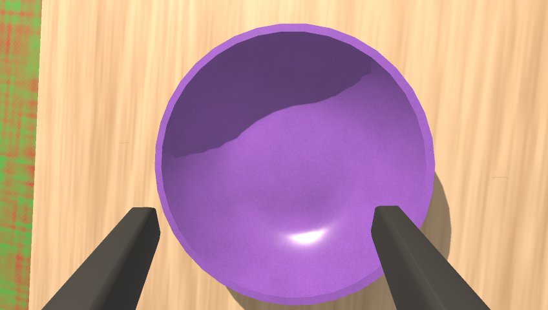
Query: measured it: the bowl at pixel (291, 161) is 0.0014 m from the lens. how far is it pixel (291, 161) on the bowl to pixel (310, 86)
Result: 0.035 m.
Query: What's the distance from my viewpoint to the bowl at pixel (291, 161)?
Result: 0.0014 m can't be right. It looks like about 0.159 m.
